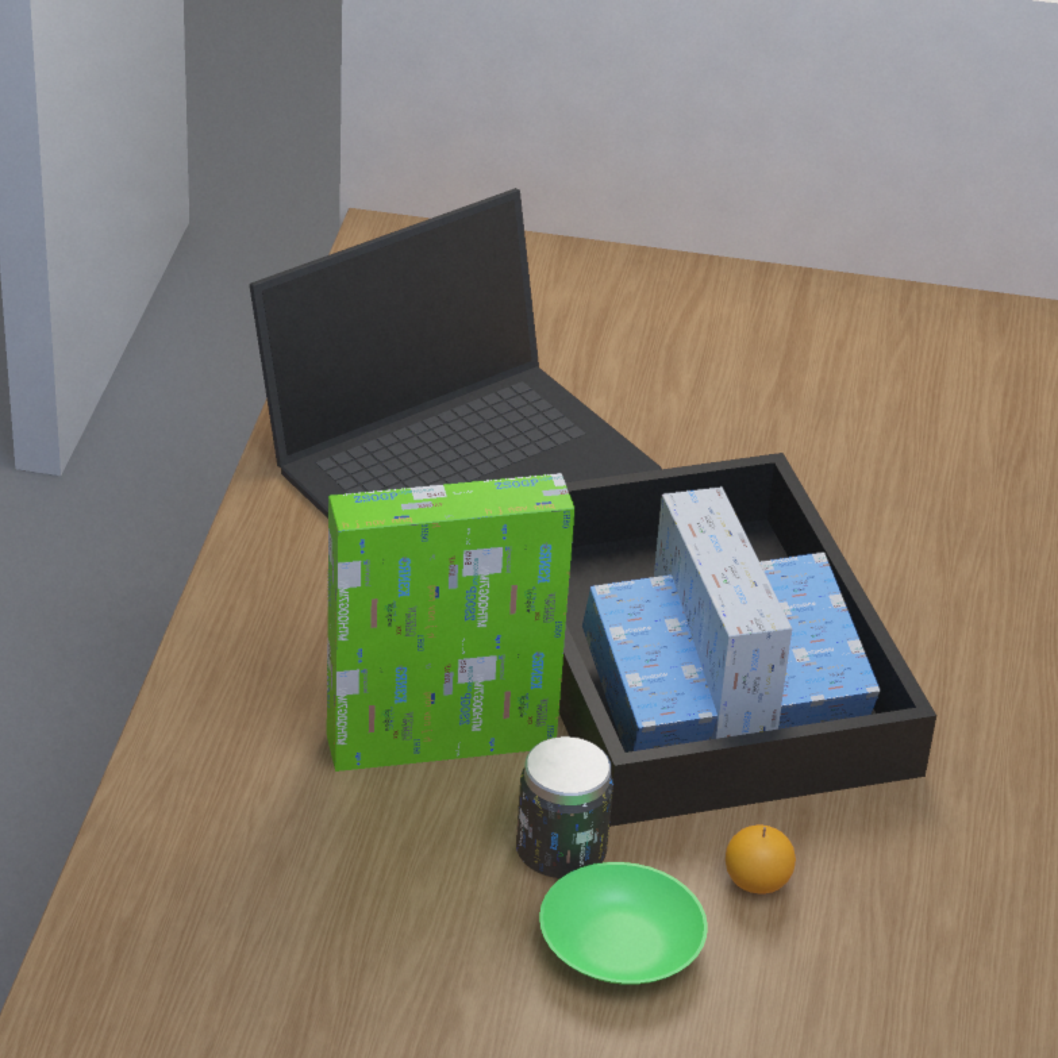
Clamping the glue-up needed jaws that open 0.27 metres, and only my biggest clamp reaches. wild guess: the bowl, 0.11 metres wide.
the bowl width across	0.14 metres
